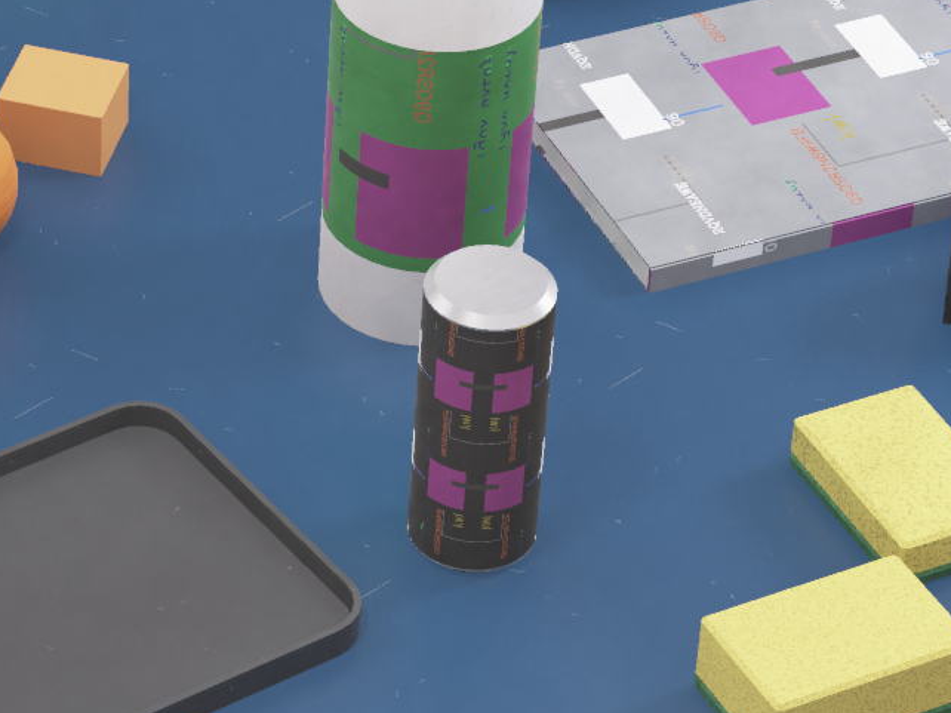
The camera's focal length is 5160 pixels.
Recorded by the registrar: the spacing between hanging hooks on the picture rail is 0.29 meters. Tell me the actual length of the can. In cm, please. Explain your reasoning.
Distance: about 206.9 cm
Edges: (471, 572), (493, 245)
Apparent size = sqrt((493 - 471)^2 + (572 - 245)^2) = 328 px
Real size = distance * apparent size / focal length = 206.9 * 328 / 5160 = 13.2 cm
